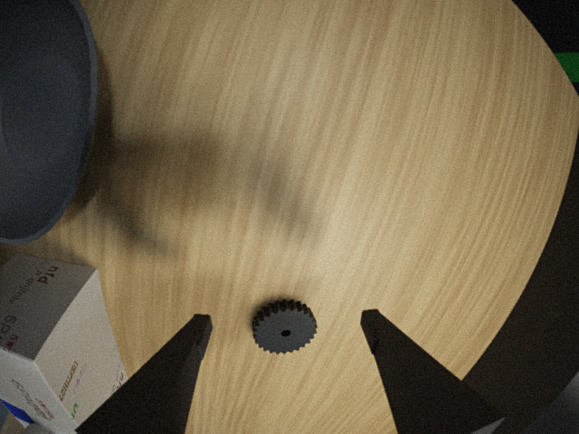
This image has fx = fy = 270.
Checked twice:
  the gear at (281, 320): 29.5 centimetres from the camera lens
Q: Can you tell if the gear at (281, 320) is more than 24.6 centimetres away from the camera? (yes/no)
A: yes
